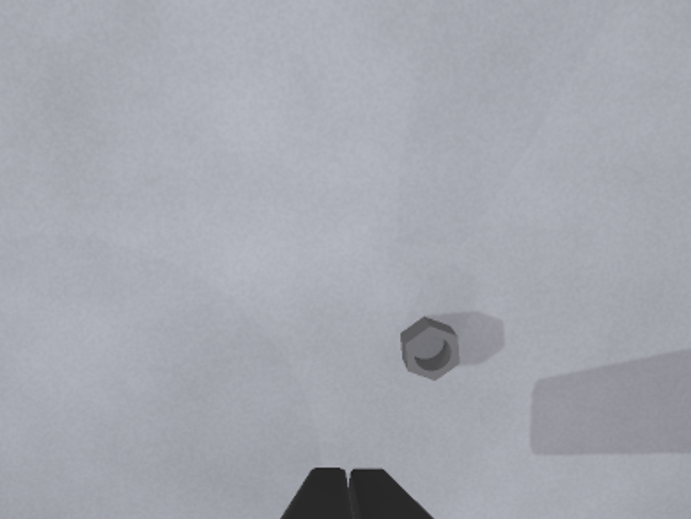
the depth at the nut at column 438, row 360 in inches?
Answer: About 5.2 inches
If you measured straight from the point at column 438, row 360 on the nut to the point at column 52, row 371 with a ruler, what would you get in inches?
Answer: About 2.9 inches
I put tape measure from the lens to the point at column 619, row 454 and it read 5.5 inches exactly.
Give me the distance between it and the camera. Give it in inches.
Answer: 5.5 inches
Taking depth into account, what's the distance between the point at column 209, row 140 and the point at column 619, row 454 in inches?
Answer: About 3.8 inches
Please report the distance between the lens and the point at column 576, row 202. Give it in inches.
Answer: About 4.8 inches
